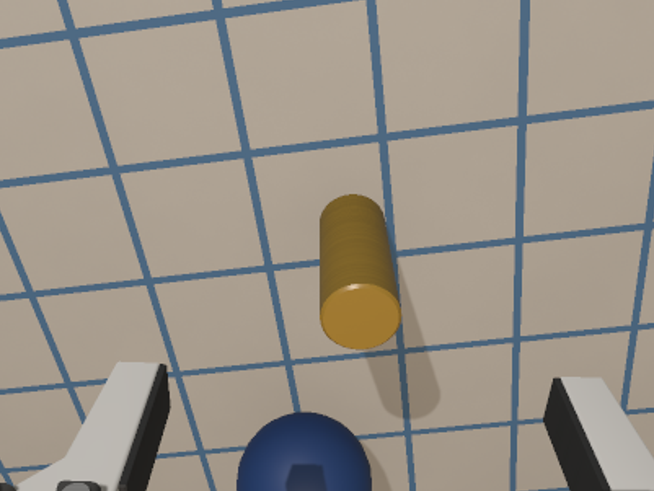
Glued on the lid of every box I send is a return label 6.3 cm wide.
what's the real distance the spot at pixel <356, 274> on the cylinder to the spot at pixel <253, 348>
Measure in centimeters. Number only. 9.8
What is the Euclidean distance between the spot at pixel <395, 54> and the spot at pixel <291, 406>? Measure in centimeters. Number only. 16
